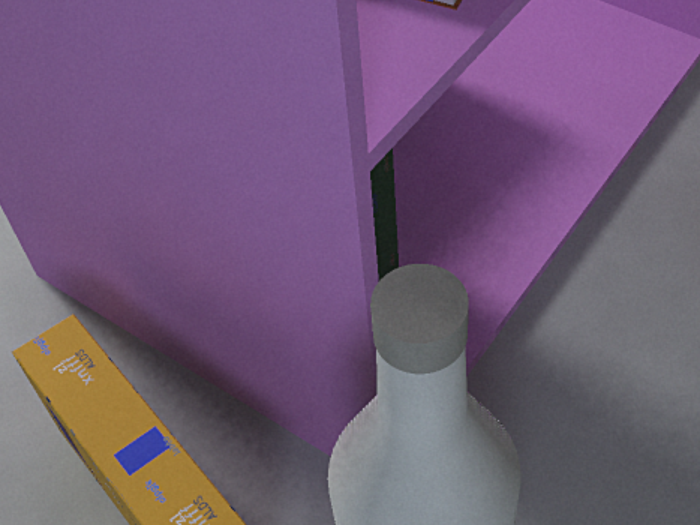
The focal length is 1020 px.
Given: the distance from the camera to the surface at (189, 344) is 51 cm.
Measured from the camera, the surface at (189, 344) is 51 cm away.
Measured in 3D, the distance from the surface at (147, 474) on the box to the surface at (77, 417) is 4.3 cm.
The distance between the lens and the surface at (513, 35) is 67.1 cm.
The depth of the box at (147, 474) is 42 cm.
